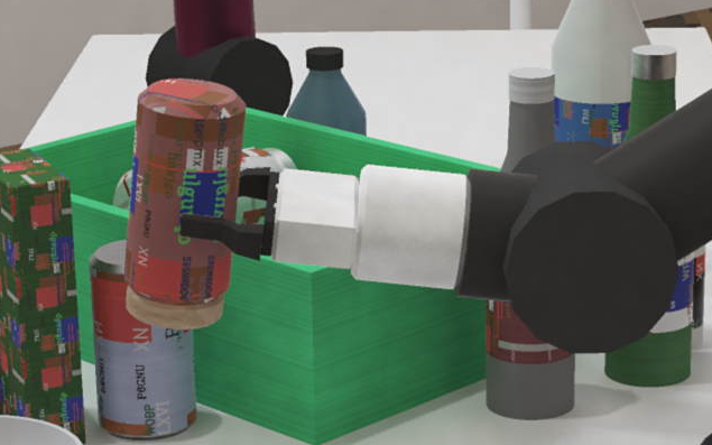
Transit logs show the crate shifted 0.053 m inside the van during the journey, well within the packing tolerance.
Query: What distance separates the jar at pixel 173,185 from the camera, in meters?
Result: 1.36 m
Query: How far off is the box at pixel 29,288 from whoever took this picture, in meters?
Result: 1.53 m
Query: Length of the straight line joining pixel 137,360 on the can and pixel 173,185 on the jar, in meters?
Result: 0.23 m
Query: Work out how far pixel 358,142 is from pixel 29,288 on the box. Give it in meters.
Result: 0.38 m
